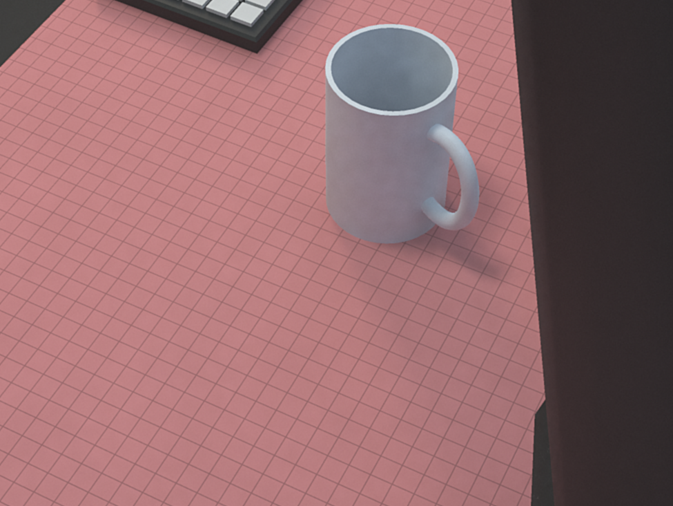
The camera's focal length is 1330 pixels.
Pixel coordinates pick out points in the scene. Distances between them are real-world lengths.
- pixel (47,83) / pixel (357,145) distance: 25 centimetres
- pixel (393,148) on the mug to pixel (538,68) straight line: 39 centimetres
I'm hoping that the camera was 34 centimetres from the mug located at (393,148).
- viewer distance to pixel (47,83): 86 centimetres
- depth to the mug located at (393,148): 72 centimetres
